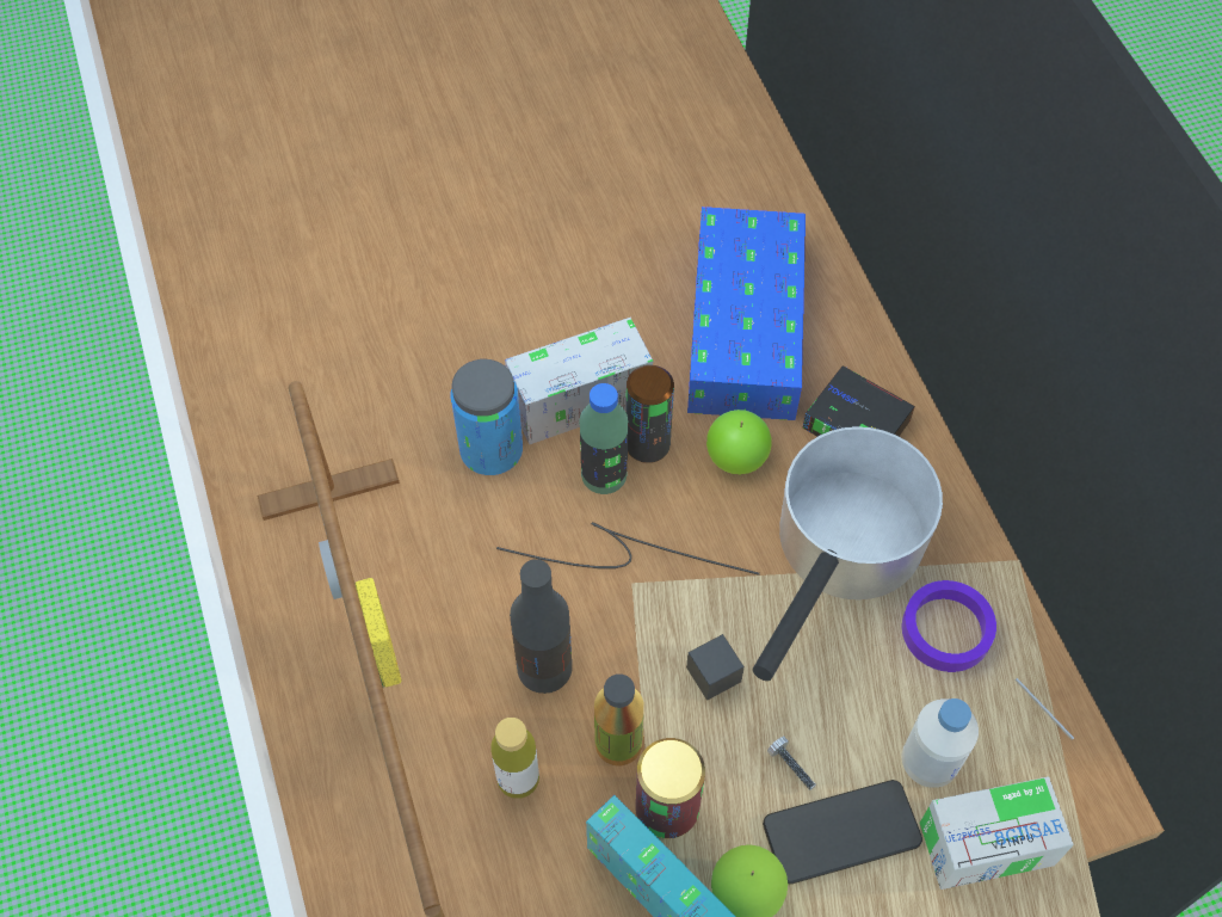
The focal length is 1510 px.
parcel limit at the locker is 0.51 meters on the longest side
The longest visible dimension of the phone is 0.15 meters.
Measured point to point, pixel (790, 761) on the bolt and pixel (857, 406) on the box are 0.44 meters apart.
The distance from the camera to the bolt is 1.57 meters.
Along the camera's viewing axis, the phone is 1.54 meters out.
